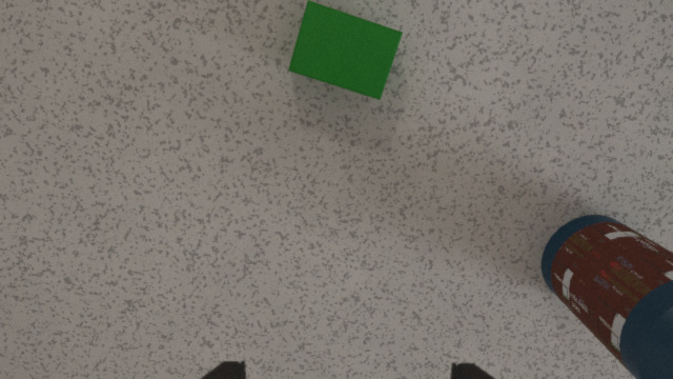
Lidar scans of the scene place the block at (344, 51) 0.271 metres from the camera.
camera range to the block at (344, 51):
0.271 metres
